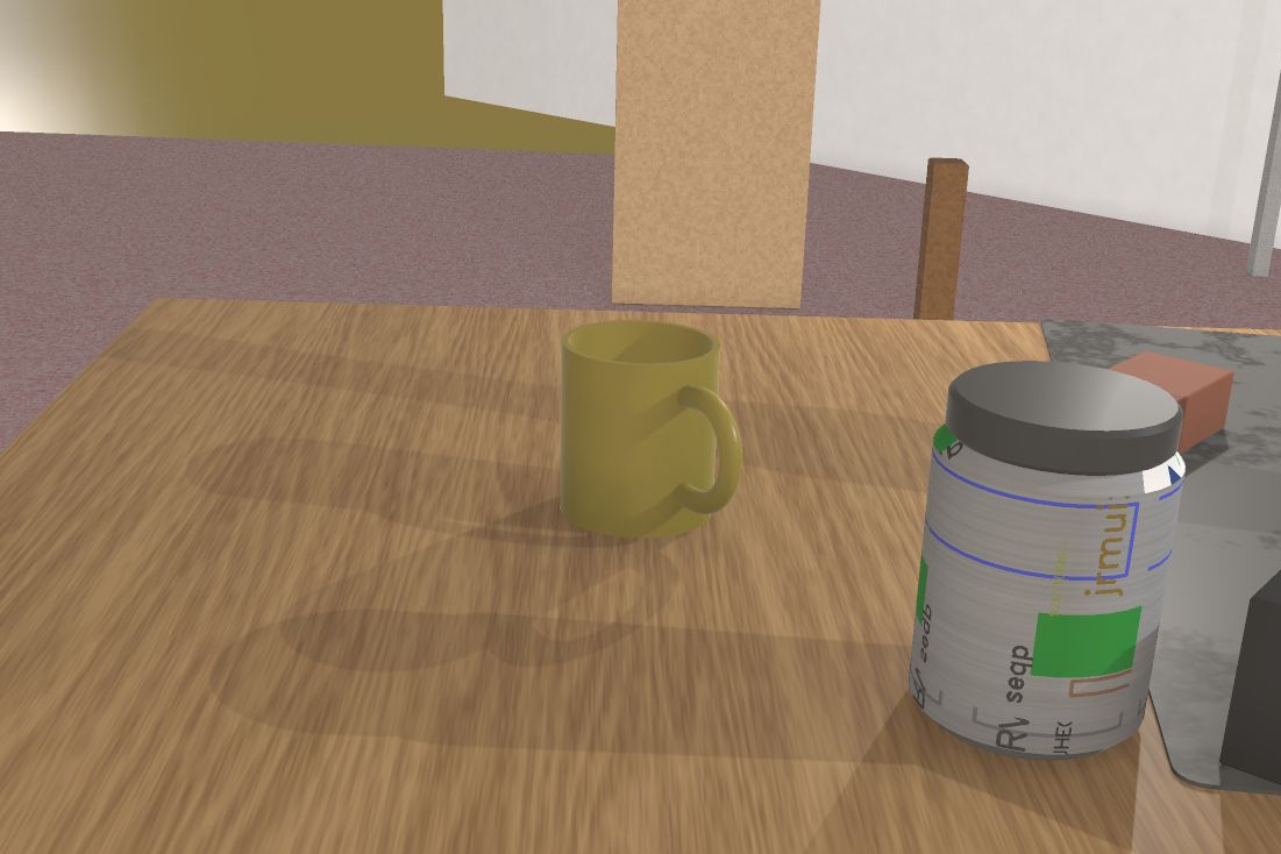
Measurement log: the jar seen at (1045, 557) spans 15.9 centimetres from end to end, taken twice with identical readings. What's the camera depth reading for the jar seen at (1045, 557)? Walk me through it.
Real span ≈ 15.9 cm (from the question)
Edge pixels: (1009, 755), (1074, 365)
Apparent span = √((1074 - 1009)² + (755 - 365)²) = 395 px
Focal length ≈ 1580 px
Distance = focal length · real span / apparent span = 1580 · 15.9 / 395 = 63.6 cm
